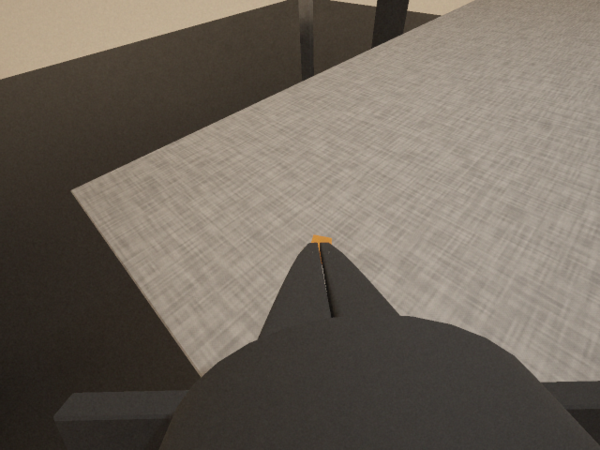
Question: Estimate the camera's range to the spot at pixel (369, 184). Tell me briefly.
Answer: Around 0.411 metres.

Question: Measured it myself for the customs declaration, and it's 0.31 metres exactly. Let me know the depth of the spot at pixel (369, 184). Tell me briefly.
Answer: 0.31 metres.

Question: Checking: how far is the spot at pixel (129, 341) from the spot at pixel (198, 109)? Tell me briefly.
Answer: Straight line: 1.437 metres.

